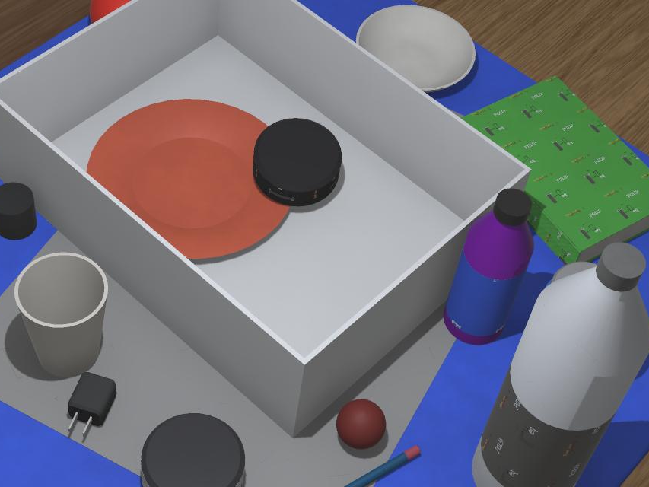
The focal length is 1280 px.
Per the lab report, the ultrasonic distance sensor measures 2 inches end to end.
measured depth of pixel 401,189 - 51 inches
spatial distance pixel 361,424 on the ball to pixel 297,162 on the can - 11 inches
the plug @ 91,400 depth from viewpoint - 42 inches
